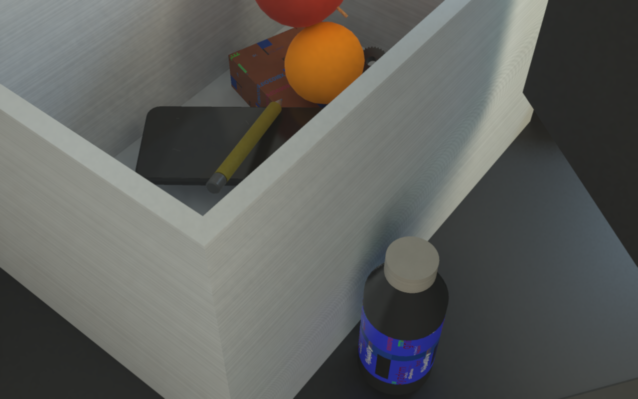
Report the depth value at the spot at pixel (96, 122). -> That's 60.1 cm.
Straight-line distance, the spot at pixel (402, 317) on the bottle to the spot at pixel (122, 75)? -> About 30.1 cm, straight-line.
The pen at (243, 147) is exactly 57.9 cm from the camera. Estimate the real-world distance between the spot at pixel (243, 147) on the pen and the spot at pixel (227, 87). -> Straight line: 15.9 cm.
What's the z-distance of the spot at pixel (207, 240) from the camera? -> That's 32.5 cm.
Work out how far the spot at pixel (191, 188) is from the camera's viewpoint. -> It's 64.1 cm away.
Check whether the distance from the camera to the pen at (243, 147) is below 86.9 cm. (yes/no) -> yes
